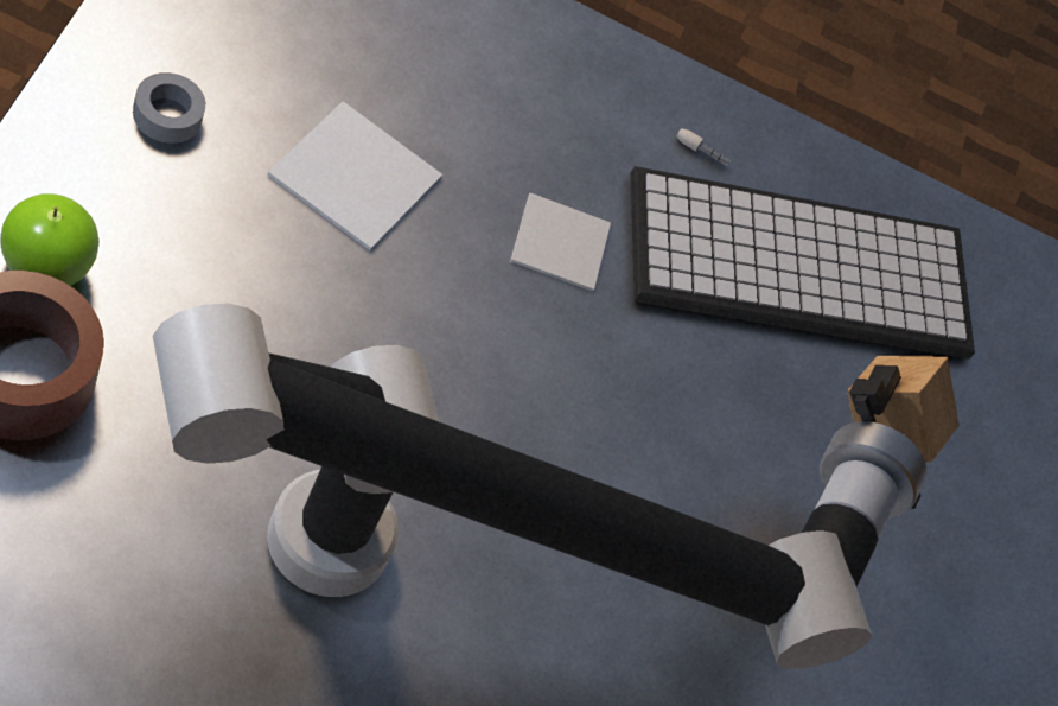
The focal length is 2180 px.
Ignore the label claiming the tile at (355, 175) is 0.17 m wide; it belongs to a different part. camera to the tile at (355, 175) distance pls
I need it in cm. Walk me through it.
True span ≈ 10.0 cm
Edge pixels: (305, 138), (406, 212)
Span in the image = √((406 − 305)² + (212 − 138)²) = 125 px
Distance = focal length × true span ÷ span in the image = 2180 × 10.0 ÷ 125 = 174.4 cm
